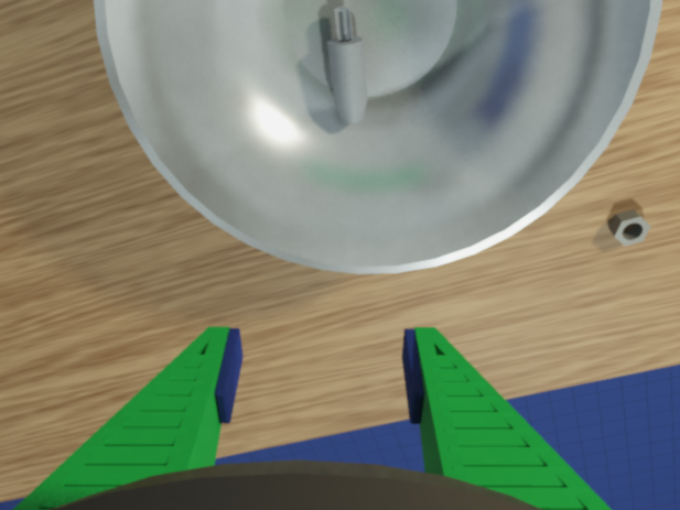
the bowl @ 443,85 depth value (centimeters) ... 21.6
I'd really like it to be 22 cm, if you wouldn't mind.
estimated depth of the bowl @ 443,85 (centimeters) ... 21.6
